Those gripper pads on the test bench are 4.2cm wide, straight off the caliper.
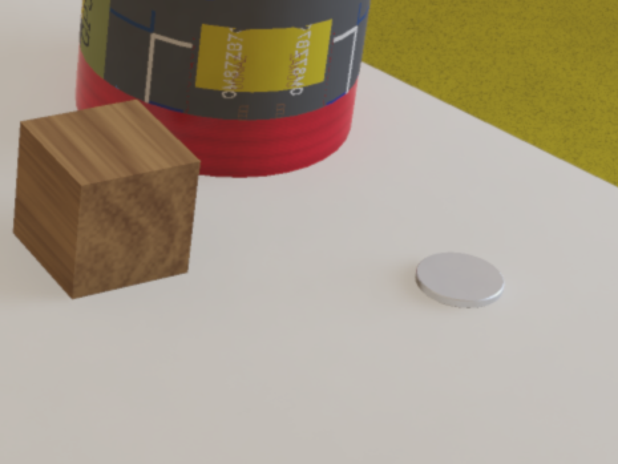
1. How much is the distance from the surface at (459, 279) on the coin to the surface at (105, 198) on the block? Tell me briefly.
About 8cm apart.
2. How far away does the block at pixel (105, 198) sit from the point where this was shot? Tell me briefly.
About 48.6cm.
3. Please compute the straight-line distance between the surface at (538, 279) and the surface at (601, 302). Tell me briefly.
Around 1.5cm.
